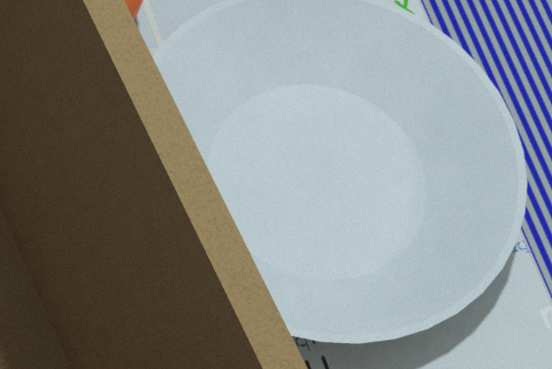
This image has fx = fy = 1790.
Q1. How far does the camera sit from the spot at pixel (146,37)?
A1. about 65 centimeters

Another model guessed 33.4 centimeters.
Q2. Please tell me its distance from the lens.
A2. about 65 centimeters

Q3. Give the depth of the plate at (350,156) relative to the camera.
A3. about 63.7 centimeters

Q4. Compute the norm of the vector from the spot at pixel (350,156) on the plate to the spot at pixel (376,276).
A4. about 4.8 centimeters

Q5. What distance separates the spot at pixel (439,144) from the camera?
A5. about 64.1 centimeters

